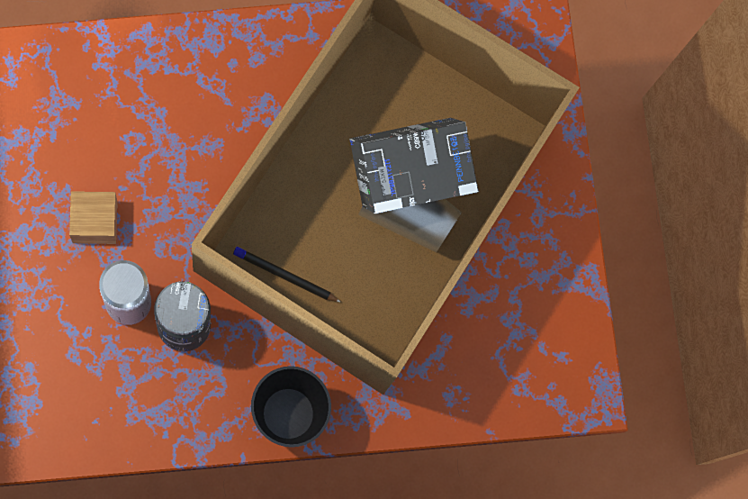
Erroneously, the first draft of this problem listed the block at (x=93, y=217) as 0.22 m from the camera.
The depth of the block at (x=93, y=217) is 2.23 m.
